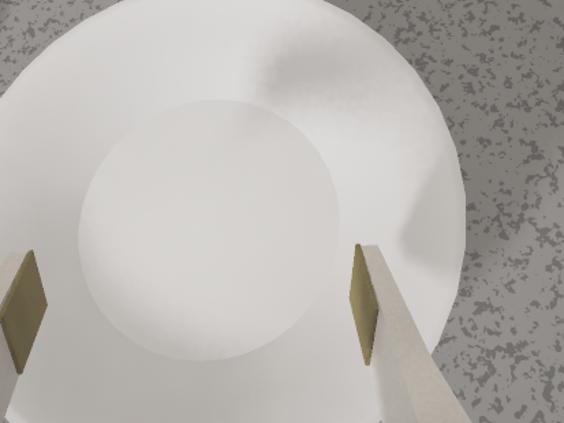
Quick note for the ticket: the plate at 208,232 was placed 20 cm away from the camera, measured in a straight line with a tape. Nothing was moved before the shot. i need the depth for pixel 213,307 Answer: 19.3 cm
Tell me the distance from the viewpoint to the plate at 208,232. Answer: 20 cm
